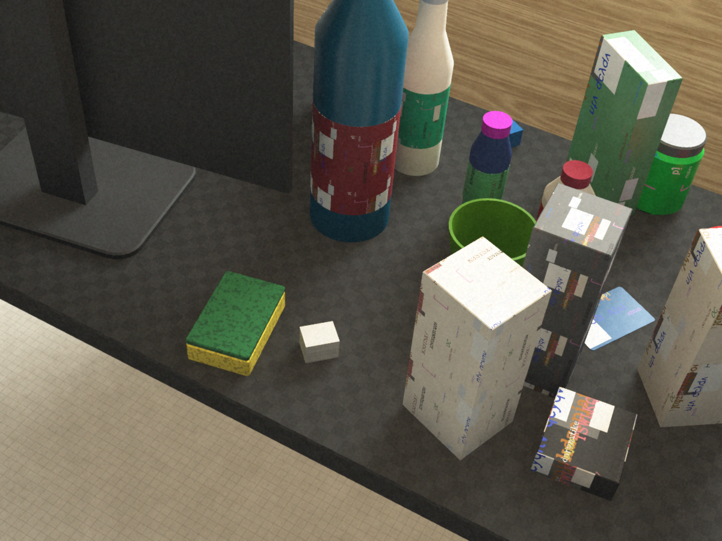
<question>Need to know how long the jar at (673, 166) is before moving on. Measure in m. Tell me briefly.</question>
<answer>Around 0.111 metres, longest side.</answer>
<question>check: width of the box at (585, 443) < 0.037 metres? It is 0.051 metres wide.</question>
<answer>no</answer>
